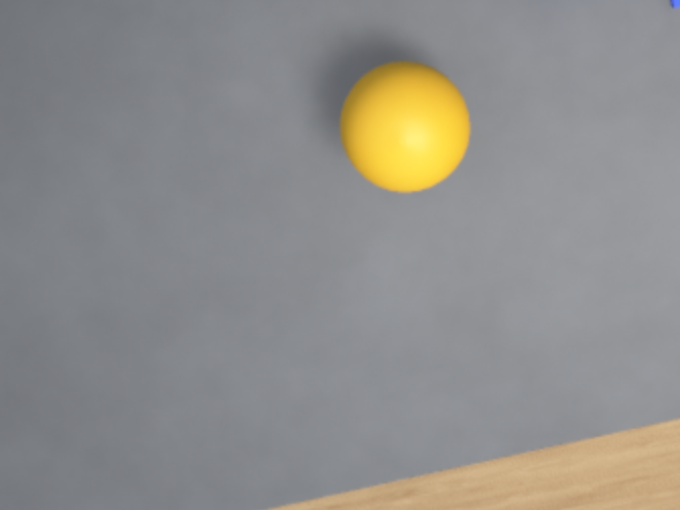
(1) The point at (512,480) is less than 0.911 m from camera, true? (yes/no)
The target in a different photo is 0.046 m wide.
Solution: No
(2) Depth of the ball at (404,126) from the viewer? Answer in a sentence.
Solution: The camera sees the ball at (404,126) at a depth of 0.329 m.
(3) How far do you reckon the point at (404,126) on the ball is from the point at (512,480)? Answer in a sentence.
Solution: The direct distance between the point at (404,126) on the ball and the point at (512,480) works out to 1.015 m.
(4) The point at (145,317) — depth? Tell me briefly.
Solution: The depth of the point at (145,317) is 0.436 m.
